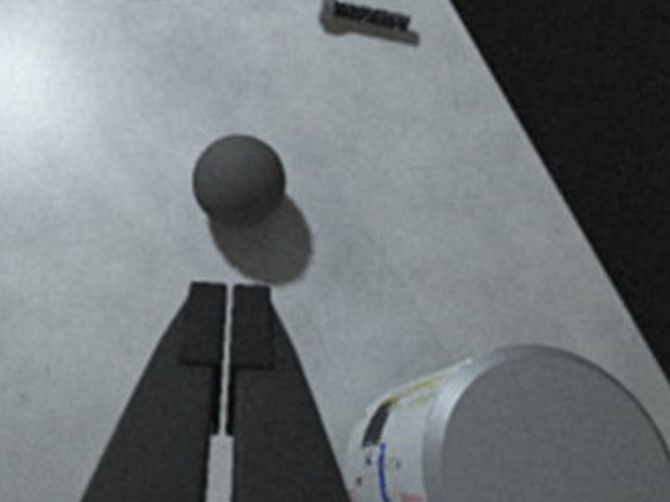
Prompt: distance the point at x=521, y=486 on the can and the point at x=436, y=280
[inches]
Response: 5.6

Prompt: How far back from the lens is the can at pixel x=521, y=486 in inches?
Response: 8.6

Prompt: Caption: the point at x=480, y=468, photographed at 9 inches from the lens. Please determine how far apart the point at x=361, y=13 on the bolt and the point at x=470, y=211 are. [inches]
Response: 4.9

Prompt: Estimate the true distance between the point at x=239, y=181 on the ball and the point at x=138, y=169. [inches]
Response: 2.7

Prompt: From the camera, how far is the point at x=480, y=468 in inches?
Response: 9

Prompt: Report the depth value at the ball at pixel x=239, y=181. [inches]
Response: 12.4

